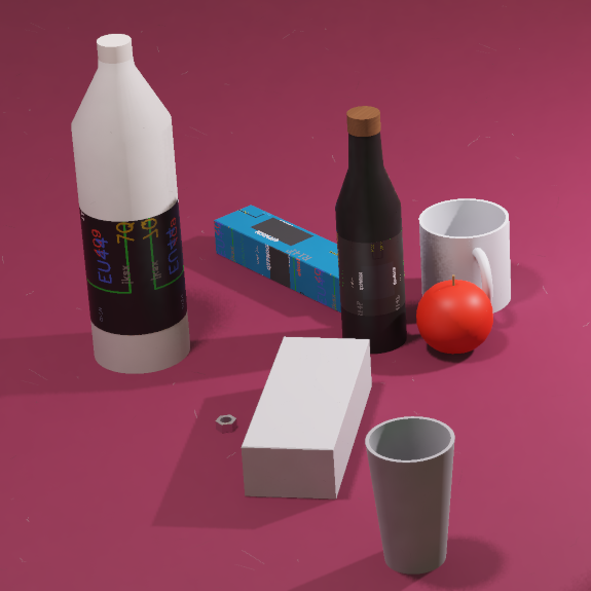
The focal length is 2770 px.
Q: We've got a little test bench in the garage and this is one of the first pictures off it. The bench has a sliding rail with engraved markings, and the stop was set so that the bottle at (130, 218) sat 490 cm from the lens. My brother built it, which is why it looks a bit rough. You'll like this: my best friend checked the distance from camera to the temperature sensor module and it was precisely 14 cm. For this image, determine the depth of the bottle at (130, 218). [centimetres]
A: 490 cm
